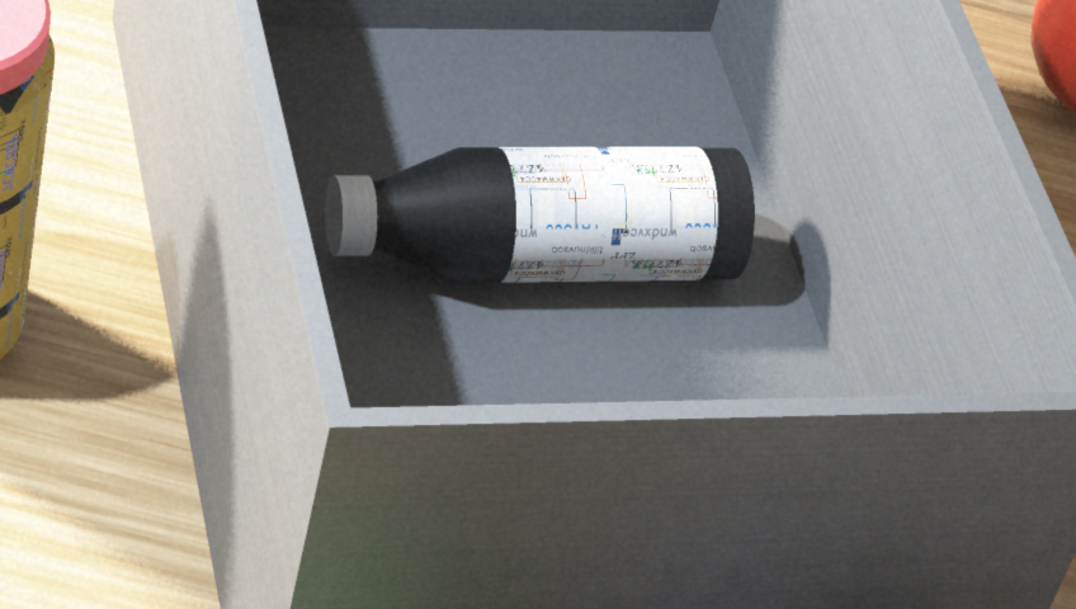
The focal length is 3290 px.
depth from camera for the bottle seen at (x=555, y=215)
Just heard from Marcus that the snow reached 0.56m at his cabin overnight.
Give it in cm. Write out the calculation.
True size ~ 16.2 cm
Edge pixels: (325, 215), (754, 215)
Size in the image = 754 - 325 = 429 px
Distance = focal length * true size / size in the image = 3290 * 16.2 / 429 = 124.2 cm
